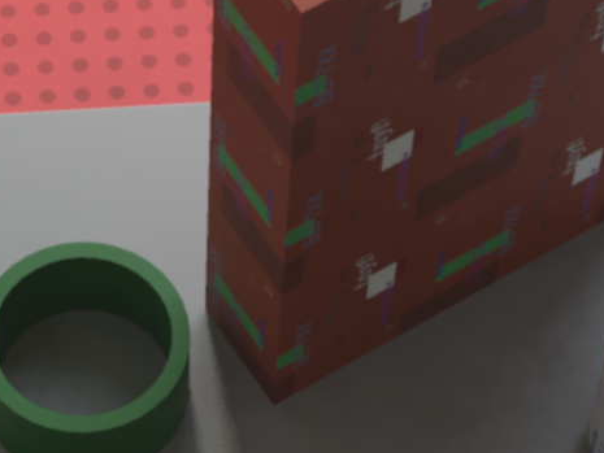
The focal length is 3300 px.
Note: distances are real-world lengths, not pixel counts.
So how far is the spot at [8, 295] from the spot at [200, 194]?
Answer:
0.12 m
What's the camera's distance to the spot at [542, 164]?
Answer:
1.4 m
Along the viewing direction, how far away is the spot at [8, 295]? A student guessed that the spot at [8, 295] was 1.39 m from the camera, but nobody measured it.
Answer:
1.41 m
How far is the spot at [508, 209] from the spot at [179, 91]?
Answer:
0.87 m
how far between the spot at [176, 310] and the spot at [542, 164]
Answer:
0.17 m
